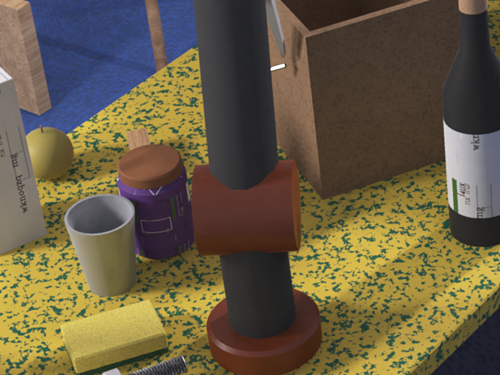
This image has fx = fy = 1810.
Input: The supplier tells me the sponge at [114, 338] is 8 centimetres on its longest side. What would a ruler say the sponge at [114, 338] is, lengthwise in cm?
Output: 8 centimetres
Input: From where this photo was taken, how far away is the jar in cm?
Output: 155 centimetres
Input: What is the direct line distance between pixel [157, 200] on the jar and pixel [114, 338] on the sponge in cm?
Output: 14 centimetres
